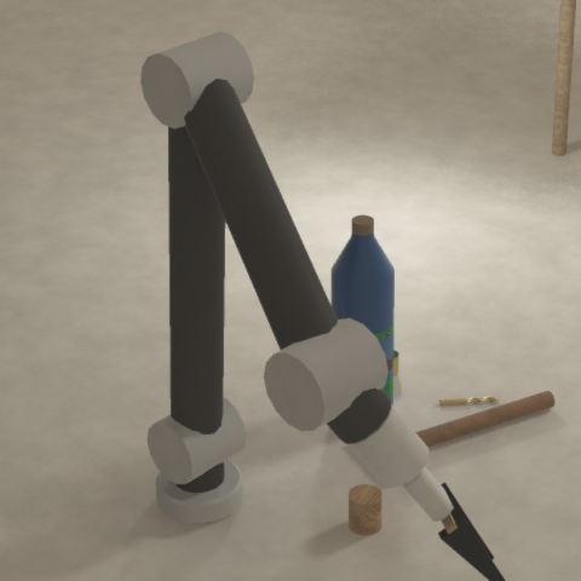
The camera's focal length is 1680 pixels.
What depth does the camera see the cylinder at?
2.15 metres
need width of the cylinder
0.04 metres
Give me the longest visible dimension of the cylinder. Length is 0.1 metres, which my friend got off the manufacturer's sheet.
0.1 metres
